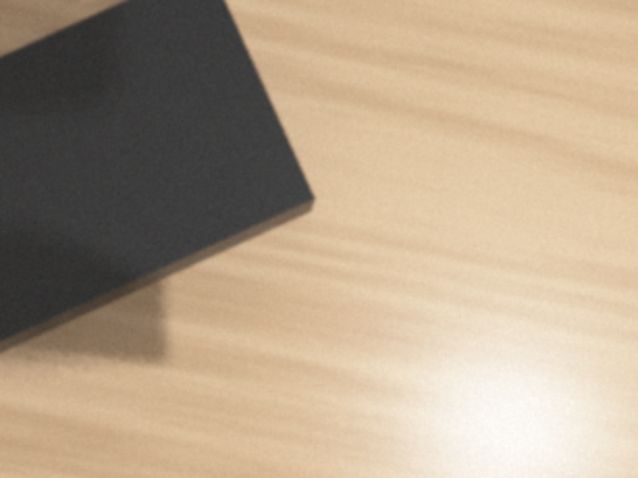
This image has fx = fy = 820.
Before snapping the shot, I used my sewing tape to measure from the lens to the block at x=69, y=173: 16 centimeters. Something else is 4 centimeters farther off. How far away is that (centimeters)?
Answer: Going by the figure you gave, it's 20 centimeters.
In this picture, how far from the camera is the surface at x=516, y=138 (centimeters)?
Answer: 19.9 centimeters from the camera.
